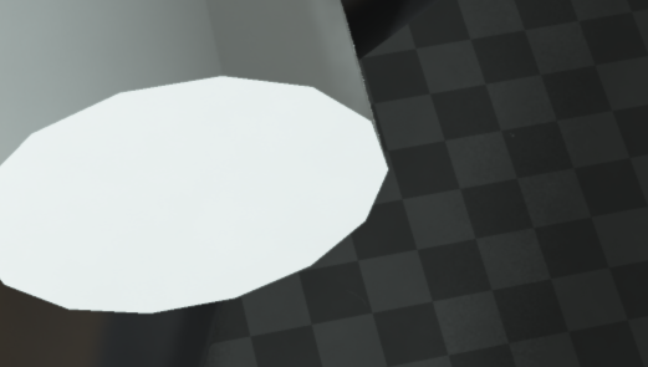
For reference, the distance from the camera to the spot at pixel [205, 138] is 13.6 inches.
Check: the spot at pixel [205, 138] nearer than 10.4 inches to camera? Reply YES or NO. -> NO
